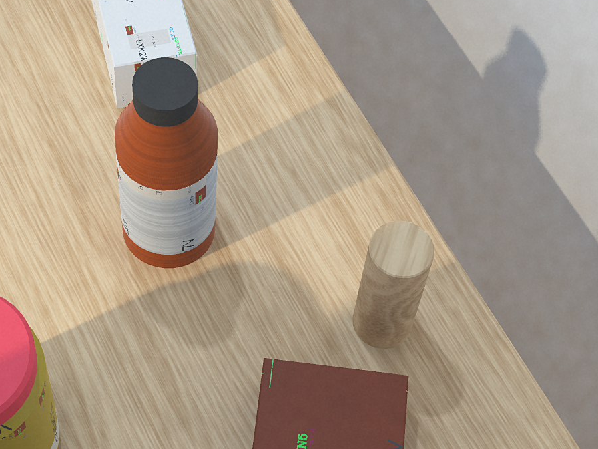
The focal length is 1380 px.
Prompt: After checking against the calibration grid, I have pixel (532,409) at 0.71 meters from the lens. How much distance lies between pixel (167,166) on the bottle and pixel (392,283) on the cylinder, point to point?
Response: 0.121 meters.

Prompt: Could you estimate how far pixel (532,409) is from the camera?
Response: 0.71 meters.

